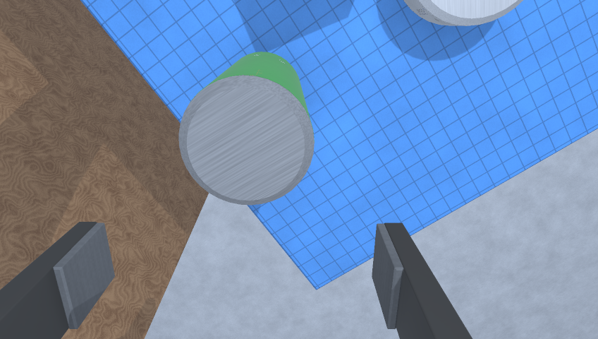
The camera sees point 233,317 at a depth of 1.29 metres.
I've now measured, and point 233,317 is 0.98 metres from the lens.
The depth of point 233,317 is 0.98 metres.
